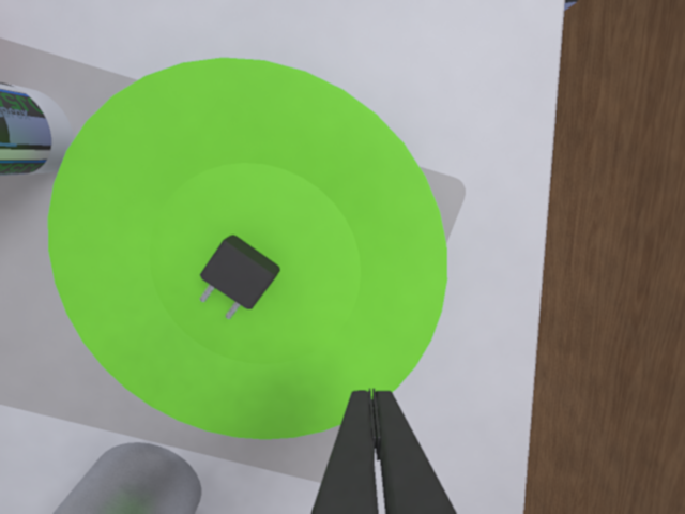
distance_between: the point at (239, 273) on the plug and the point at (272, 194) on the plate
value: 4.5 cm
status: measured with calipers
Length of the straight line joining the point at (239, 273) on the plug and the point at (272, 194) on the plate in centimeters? 4.5 centimeters
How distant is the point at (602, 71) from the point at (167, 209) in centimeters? 64.4 centimeters
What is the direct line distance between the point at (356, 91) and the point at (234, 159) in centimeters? 7 centimeters
